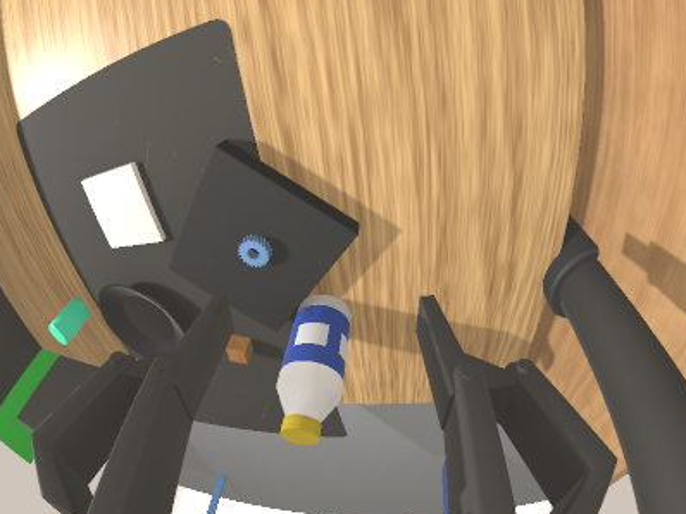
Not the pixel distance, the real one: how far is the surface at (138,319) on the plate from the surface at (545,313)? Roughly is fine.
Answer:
Approximately 53 cm.
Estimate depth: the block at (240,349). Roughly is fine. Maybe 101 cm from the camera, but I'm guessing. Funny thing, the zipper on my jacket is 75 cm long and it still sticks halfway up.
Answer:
Approximately 36 cm.
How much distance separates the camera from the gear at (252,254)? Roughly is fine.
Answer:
Approximately 28 cm.
